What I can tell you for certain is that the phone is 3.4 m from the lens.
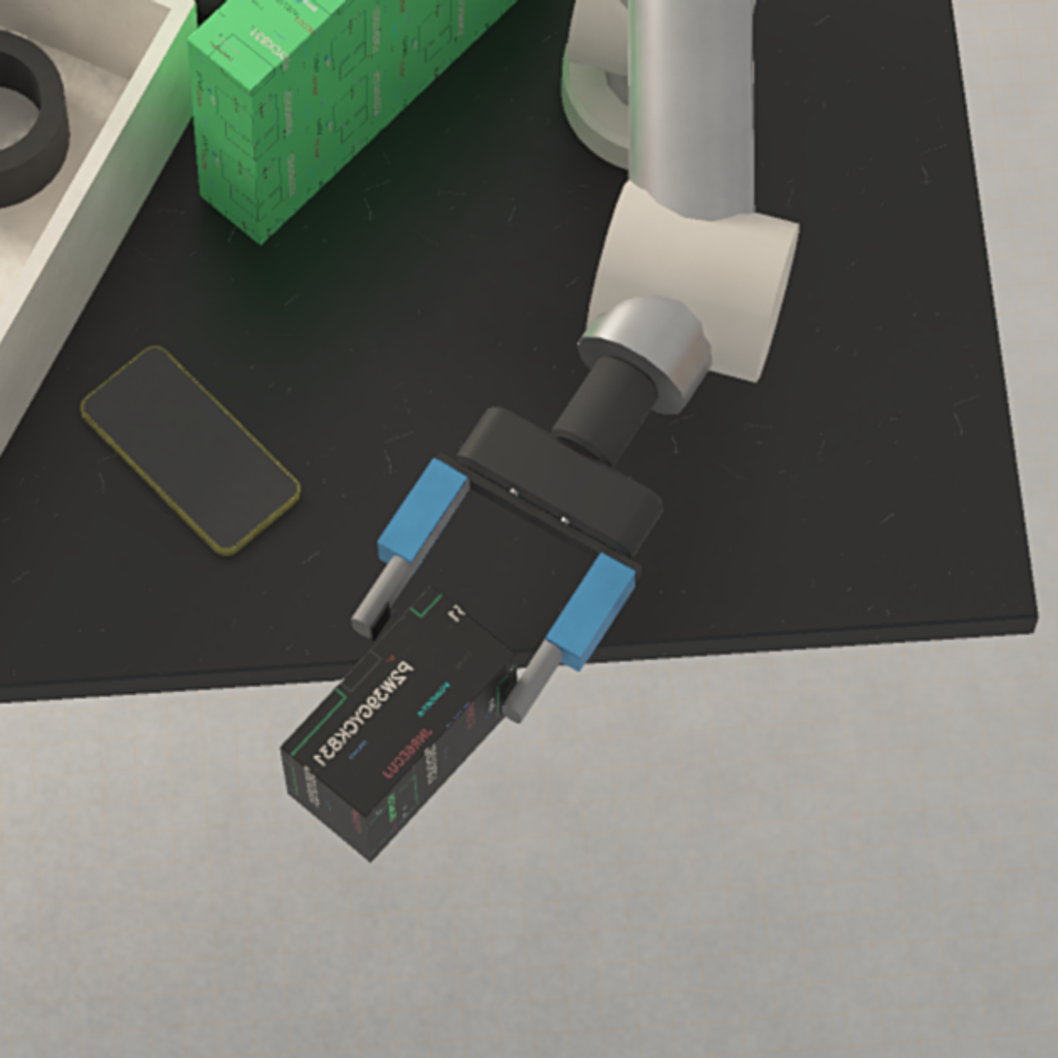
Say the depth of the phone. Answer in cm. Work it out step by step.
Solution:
Distance ~ 340.0 cm (from the question)
So the depth is 340.0 cm.
